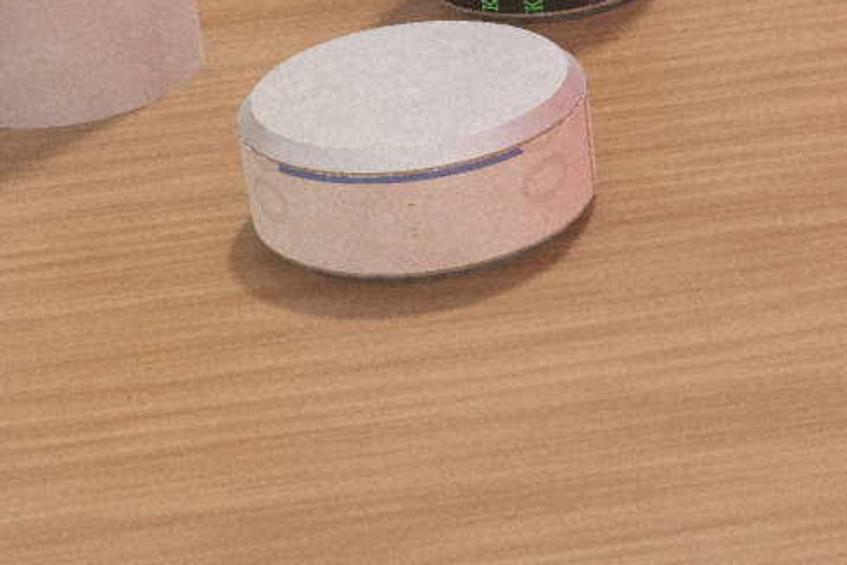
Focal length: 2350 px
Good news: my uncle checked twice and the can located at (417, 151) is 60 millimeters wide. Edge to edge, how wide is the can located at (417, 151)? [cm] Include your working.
Actual span = 6.0 cm (your figure)
There's nothing to calculate: the width is 6.0 cm.
